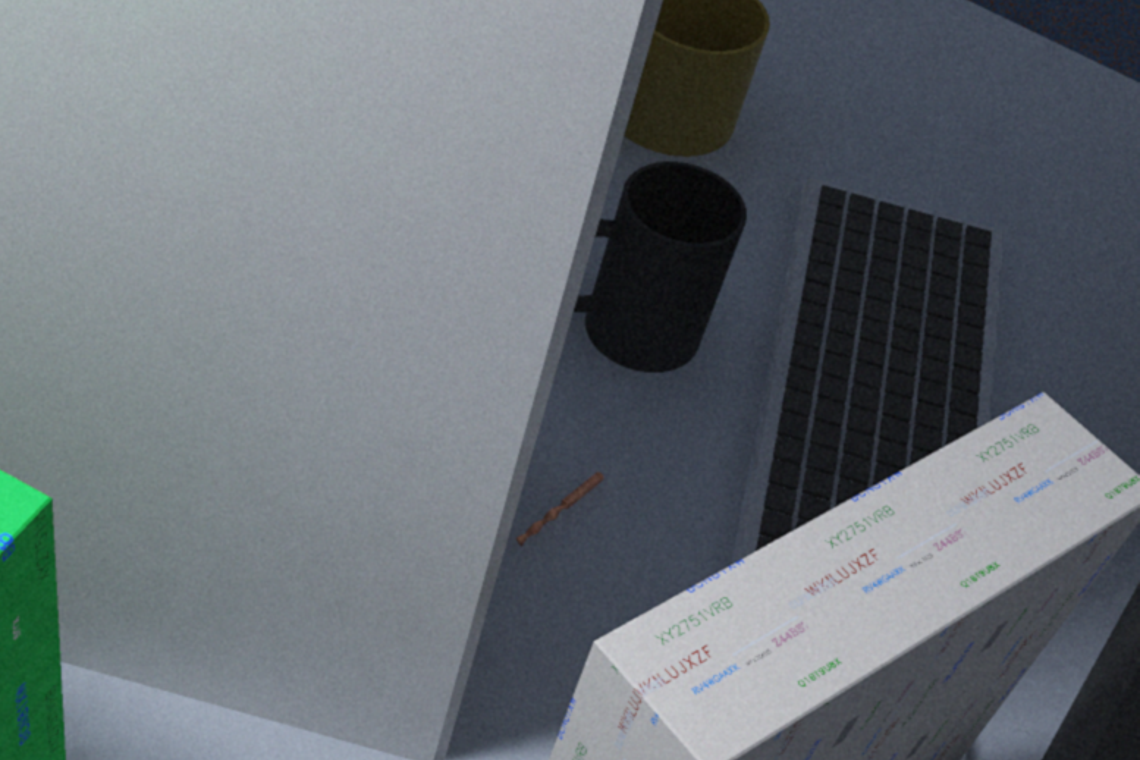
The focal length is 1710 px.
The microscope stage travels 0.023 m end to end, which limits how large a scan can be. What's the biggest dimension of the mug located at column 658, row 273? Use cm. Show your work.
Depth ≈ 98.2 cm
Edges: (618, 364), (694, 164)
Size in the image = √((694 - 618)² + (364 - 164)²) = 214 px
Real size = depth × size in the image / focal length = 98.2 × 214 / 1710 = 12.3 cm
